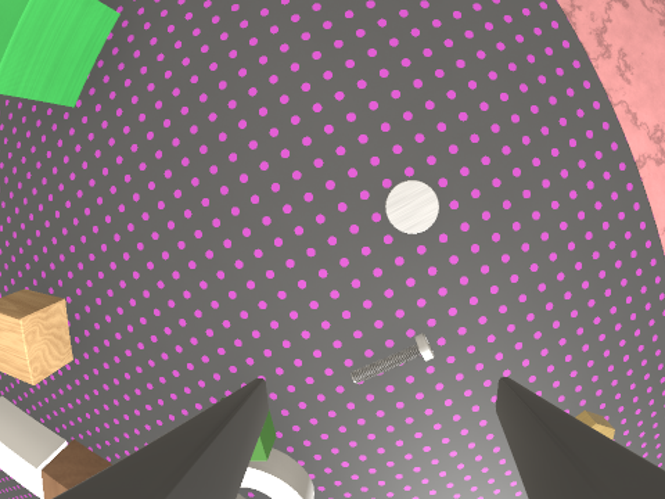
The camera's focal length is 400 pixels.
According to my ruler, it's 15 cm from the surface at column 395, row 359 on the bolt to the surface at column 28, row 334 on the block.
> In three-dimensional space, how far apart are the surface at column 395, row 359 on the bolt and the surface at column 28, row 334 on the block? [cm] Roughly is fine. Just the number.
15
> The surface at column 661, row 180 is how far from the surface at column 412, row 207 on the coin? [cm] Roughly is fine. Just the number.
111
